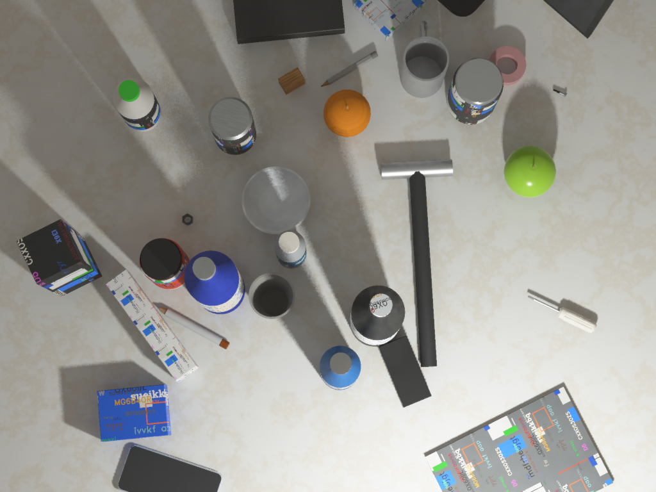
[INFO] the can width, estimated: 6 centimeters
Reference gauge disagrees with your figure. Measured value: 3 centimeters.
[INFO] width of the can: 3 centimeters
